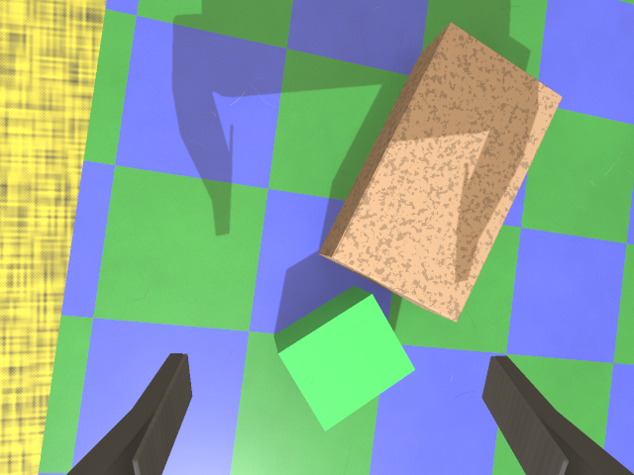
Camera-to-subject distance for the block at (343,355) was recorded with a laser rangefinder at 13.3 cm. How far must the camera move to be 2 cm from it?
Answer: 11.3 cm
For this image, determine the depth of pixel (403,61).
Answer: About 16.3 cm
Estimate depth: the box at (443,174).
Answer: About 13.6 cm
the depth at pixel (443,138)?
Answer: About 13.6 cm
